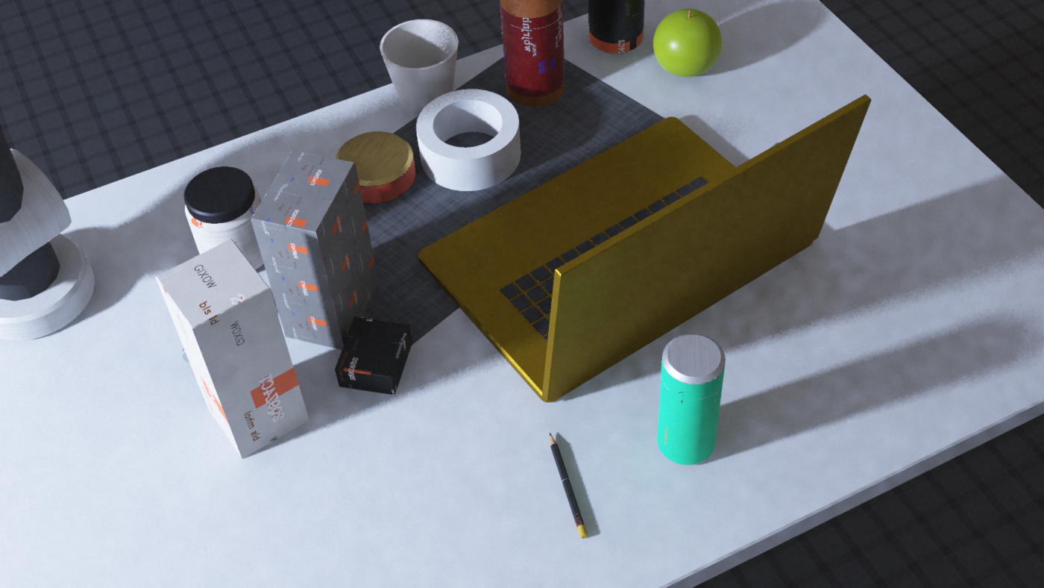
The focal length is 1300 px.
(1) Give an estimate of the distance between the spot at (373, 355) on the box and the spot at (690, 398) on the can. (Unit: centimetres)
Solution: ~31.9 centimeters.
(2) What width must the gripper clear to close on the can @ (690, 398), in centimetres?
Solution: ~5.1 centimeters.
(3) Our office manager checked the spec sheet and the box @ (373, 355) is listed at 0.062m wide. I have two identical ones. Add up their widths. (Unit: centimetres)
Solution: 12.4 centimeters.
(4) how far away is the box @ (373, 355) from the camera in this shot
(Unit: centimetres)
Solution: ~123.4 centimeters.
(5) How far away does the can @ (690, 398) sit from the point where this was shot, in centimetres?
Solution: ~109.2 centimeters.
